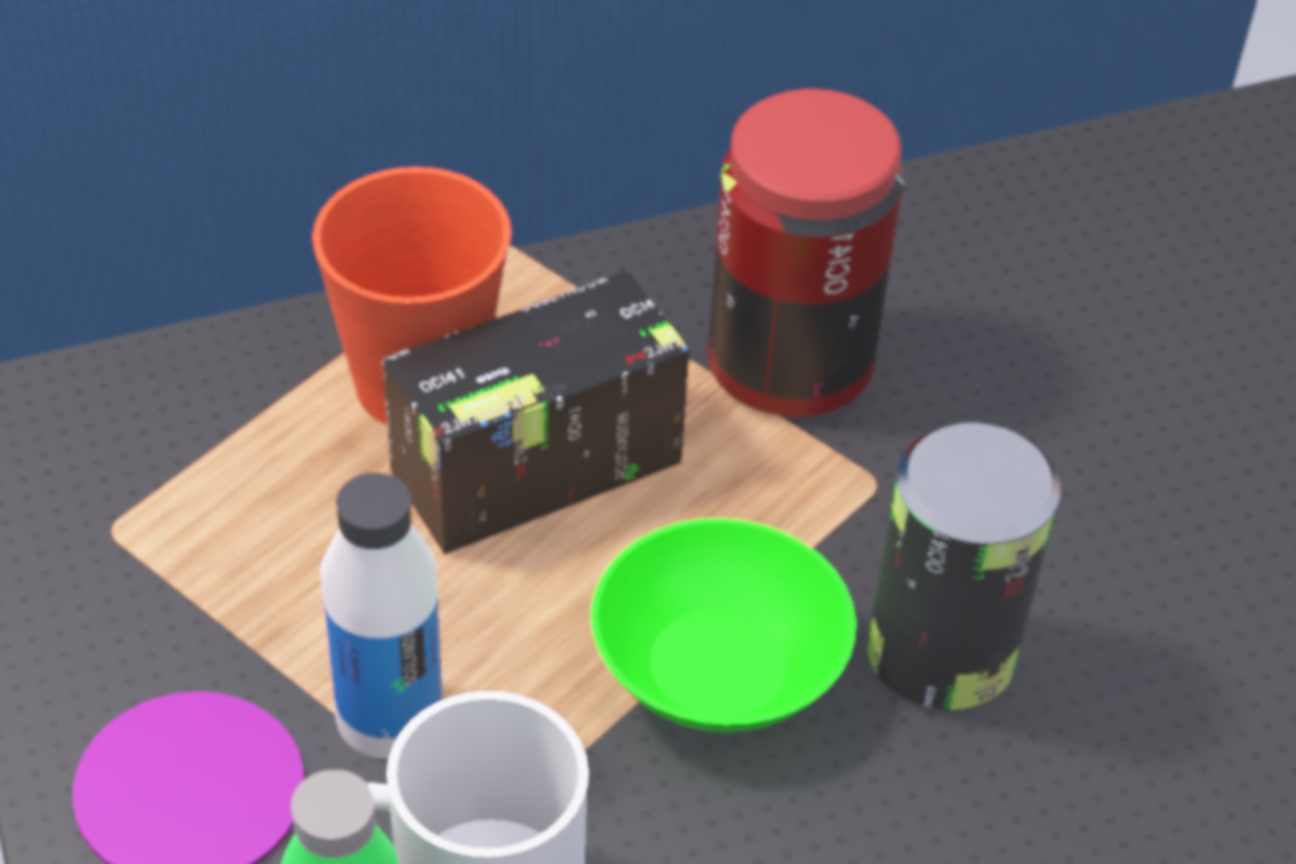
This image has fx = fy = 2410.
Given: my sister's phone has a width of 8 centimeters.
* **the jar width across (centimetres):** 8
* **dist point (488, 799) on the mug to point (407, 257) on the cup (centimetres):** 30
